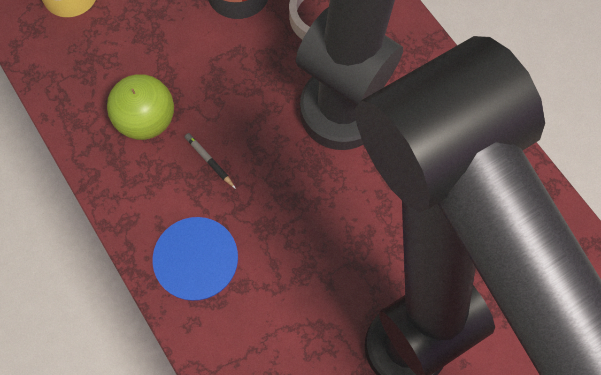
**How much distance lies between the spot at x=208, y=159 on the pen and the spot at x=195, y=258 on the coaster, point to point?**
129 mm.

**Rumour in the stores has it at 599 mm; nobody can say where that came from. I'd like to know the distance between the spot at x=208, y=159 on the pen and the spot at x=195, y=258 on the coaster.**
129 mm.

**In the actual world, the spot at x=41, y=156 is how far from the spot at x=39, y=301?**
333 mm.

